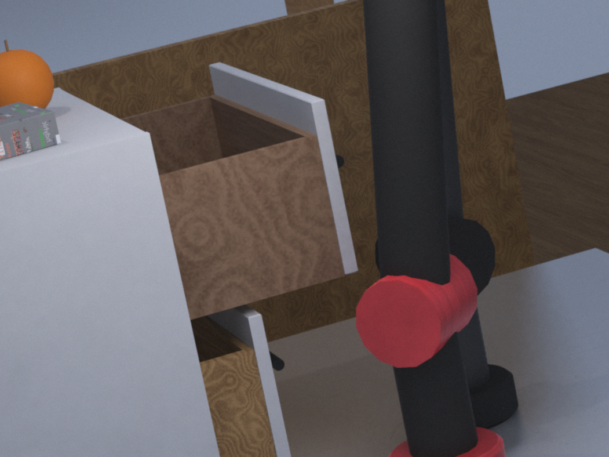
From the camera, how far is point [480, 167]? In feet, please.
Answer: 9
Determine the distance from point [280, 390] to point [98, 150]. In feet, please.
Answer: 1.6
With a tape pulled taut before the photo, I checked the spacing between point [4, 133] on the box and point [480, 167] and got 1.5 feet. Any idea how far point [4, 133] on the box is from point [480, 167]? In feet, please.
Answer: 1.5
